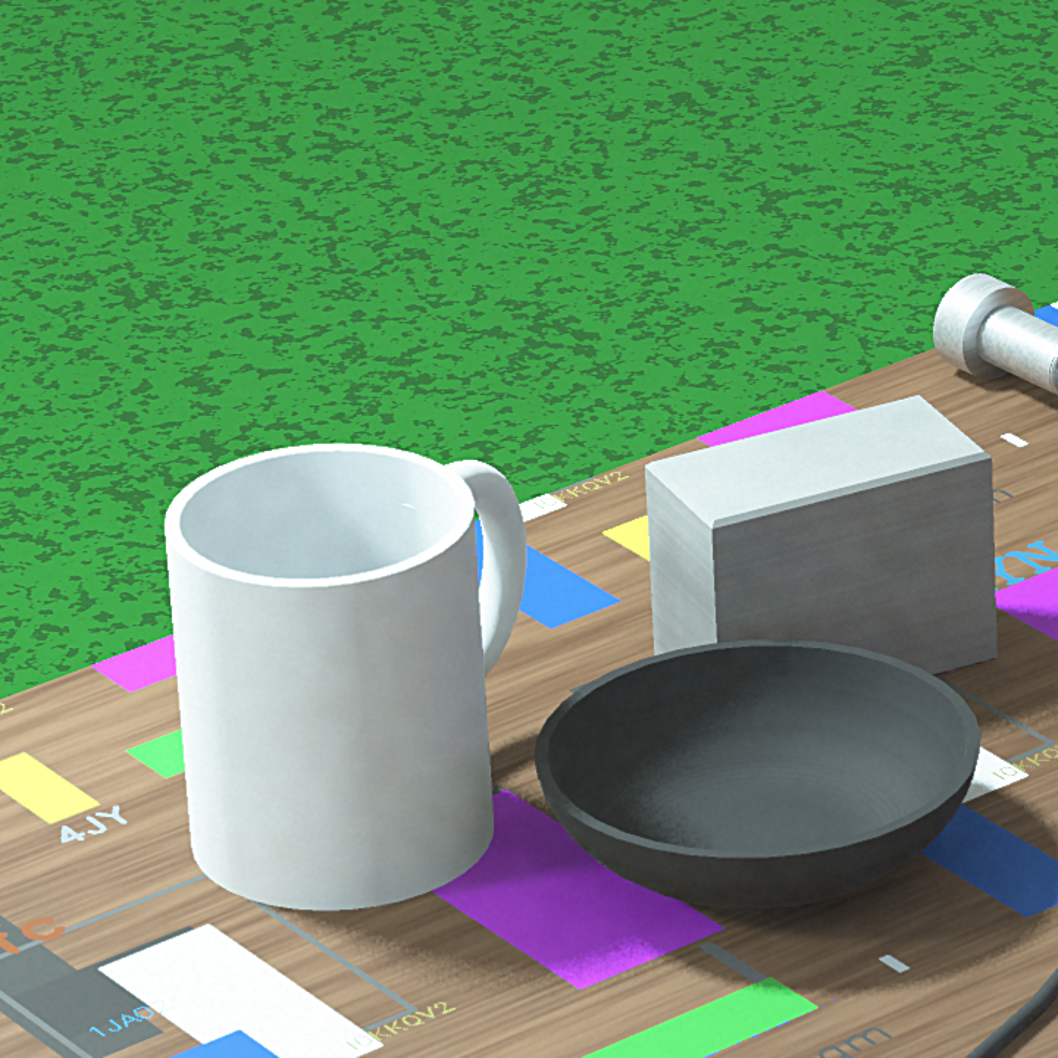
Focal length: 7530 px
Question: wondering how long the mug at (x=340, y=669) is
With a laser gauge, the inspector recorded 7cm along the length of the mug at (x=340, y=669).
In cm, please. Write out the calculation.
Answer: Physical size = 7.0 cm (from the question)
There's nothing to calculate: the length is 7.0 cm.
